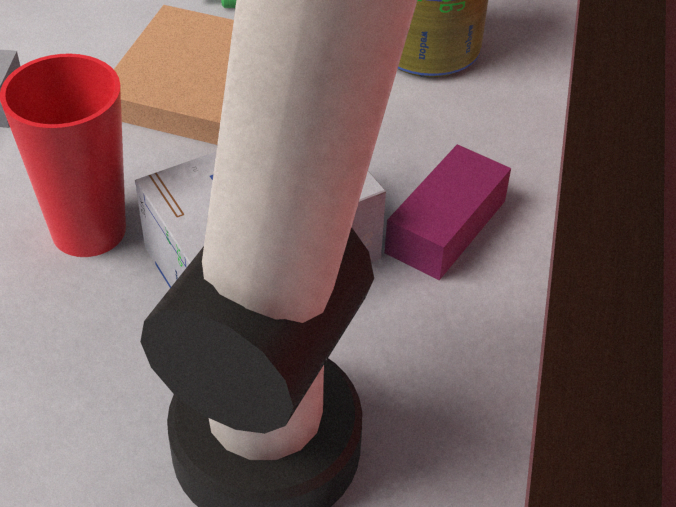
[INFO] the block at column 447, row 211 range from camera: 67.3 centimetres
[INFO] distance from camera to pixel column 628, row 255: 167.2 centimetres
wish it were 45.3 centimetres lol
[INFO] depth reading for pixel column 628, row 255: 167.2 centimetres
